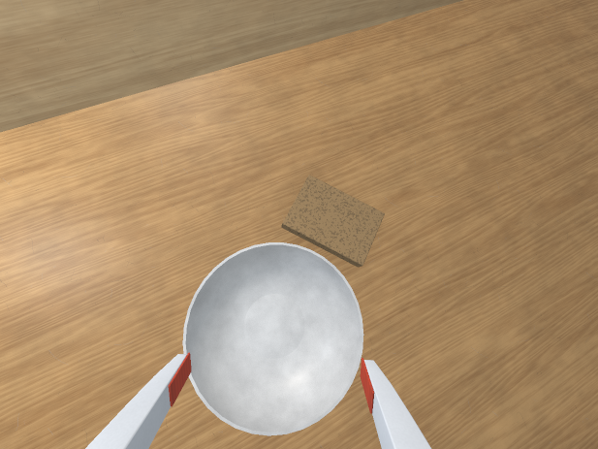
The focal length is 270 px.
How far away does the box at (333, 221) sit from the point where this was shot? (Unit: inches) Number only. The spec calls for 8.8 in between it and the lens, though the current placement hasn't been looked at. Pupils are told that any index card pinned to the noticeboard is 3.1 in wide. 14.8
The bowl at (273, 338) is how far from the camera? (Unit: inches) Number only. 13.4
